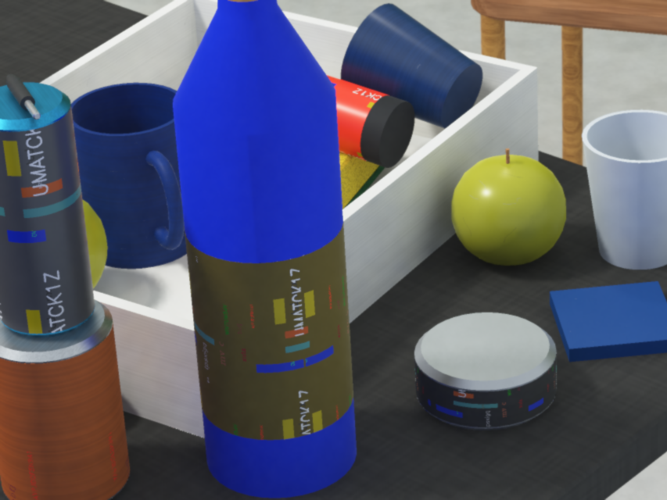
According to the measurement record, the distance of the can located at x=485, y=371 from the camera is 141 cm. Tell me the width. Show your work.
Depth ≈ 141.0 cm (given)
Opposite edges: (415, 371), (556, 371)
Apparent size = 556 - 415 = 141 px
Focal length ≈ 2370 px
True size = depth · apparent size / focal length = 141.0 · 141 / 2370 = 8.4 cm
